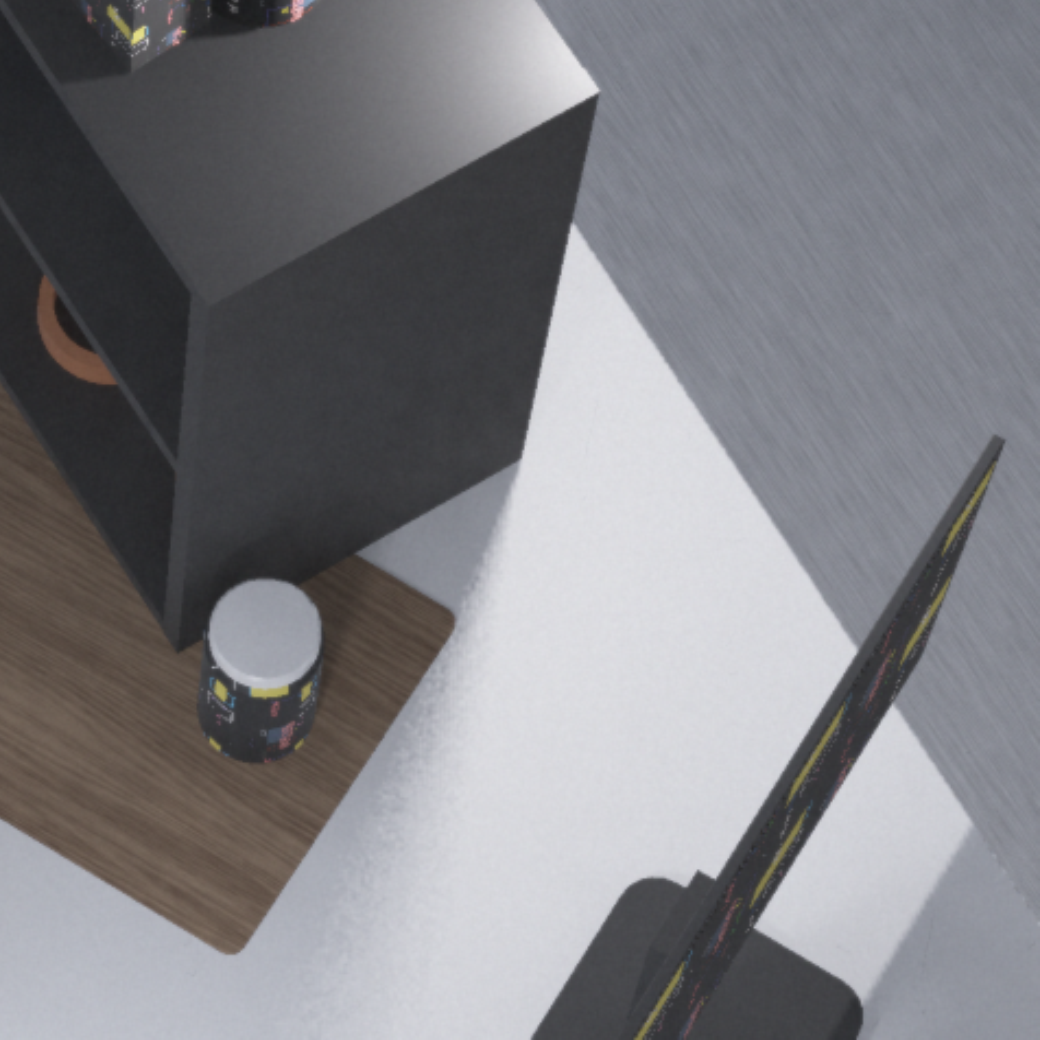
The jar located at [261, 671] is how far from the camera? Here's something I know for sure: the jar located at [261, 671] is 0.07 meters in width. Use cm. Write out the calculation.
Physical size = 7.0 cm (as stated)
Opposite edges: (202, 662), (319, 679)
Apparent size = sqrt((319 - 202)^2 + (679 - 662)^2) = 118 px
Focal length ≈ 6440 px
Distance from the camera = focal length * physical size / apparent size = 6440 * 7.0 / 118 = 382.0 cm
